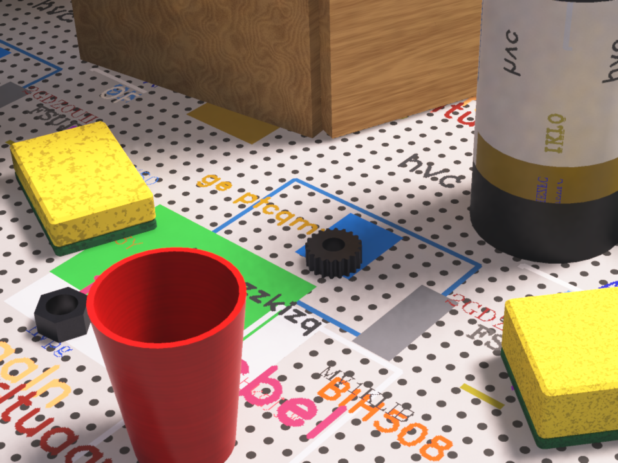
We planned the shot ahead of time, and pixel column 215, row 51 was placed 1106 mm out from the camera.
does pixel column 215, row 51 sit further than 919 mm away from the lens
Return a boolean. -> True
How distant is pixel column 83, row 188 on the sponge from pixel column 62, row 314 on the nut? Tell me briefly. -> I get 138 mm.
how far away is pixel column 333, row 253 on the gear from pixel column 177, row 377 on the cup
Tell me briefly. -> Straight line: 251 mm.
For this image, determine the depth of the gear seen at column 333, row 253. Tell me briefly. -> The depth is 927 mm.
